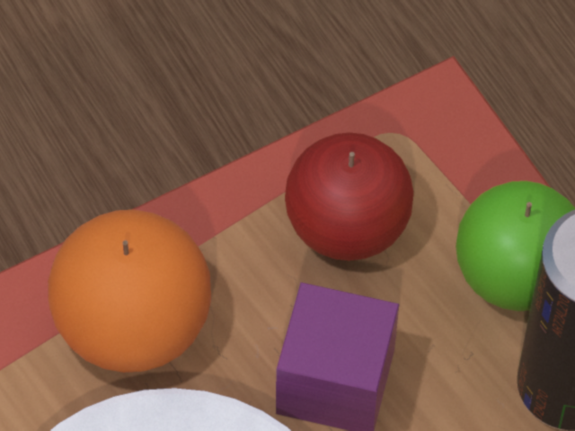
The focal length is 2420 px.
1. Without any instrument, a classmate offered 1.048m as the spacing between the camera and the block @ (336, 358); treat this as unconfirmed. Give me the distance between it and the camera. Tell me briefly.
Looks like 1.152m.
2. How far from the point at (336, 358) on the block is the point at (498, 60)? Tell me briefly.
Looks like 1.007m.
